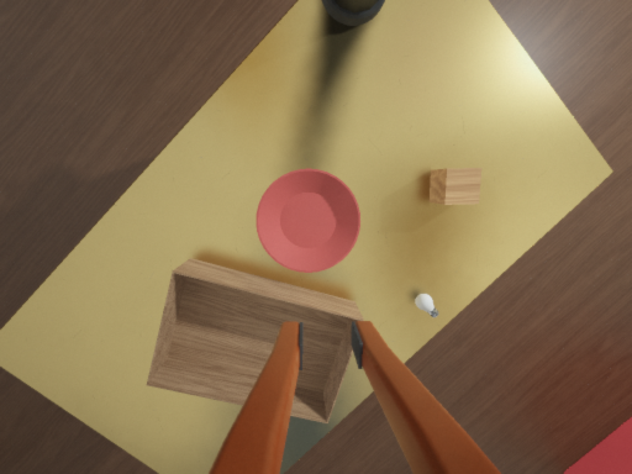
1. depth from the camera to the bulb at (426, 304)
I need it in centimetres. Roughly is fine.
Approx. 45 cm
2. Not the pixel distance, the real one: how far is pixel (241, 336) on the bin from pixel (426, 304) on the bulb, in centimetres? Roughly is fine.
Approx. 29 cm
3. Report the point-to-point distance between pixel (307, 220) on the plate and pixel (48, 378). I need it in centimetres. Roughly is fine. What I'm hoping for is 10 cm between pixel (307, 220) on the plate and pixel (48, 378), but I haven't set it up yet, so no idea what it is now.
Approx. 48 cm
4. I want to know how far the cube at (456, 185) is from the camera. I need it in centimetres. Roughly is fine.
Approx. 40 cm
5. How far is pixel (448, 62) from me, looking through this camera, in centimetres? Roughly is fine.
Approx. 41 cm
